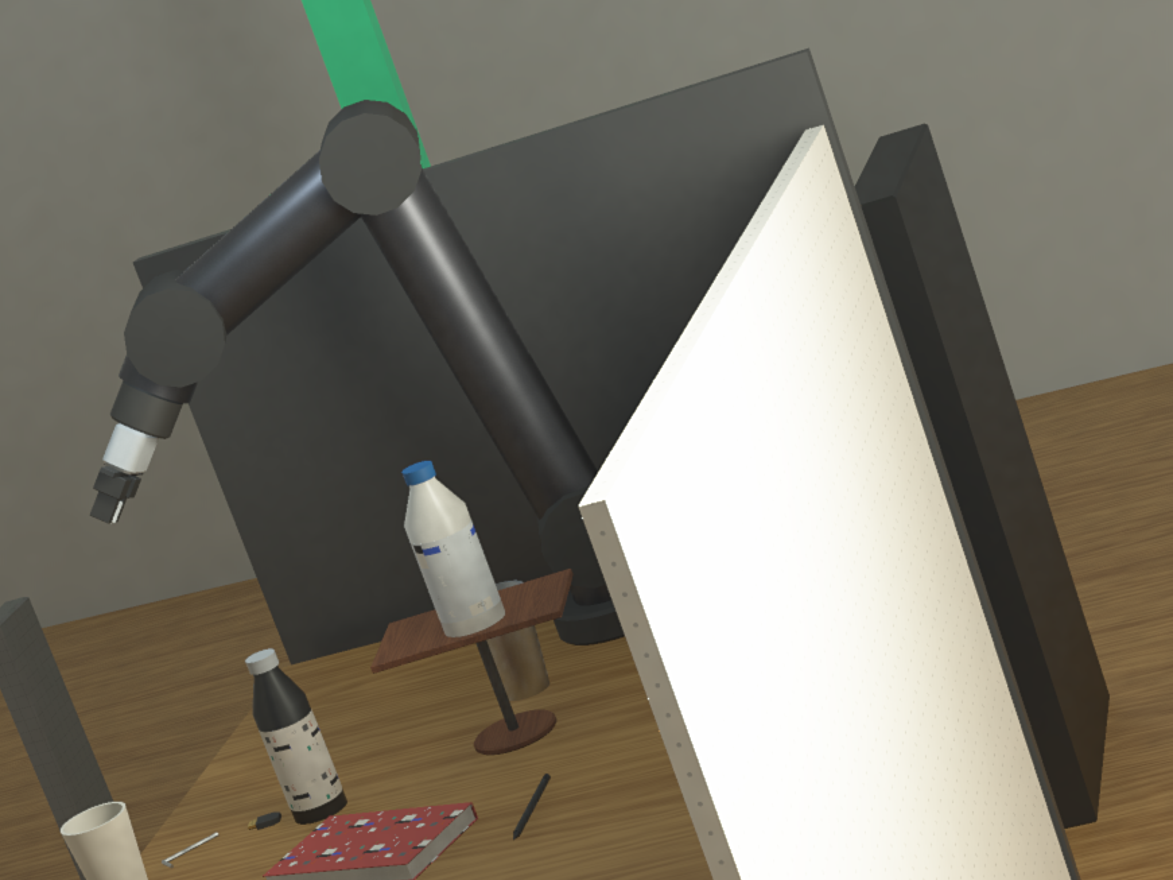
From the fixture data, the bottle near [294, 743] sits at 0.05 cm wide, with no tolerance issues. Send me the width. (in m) Roughly 0.05m. The 0.05 cm figure must have the wrong number or unit.
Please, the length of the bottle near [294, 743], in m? Approximately 0.18m
